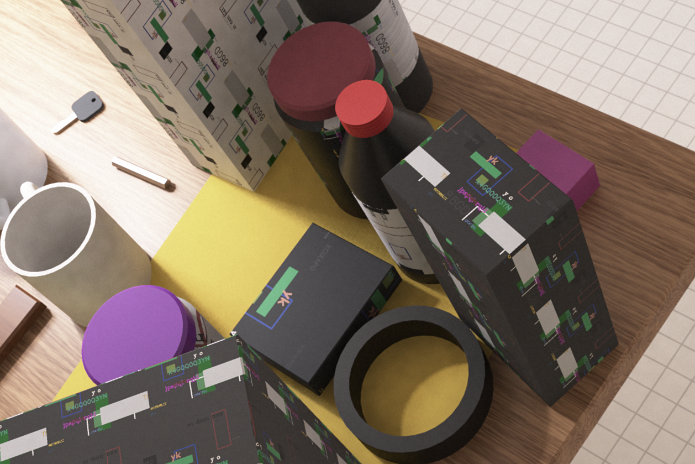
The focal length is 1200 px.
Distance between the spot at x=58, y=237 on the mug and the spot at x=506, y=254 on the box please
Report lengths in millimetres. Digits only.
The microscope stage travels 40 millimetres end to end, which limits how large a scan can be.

403

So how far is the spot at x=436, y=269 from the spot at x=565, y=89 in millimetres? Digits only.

1301

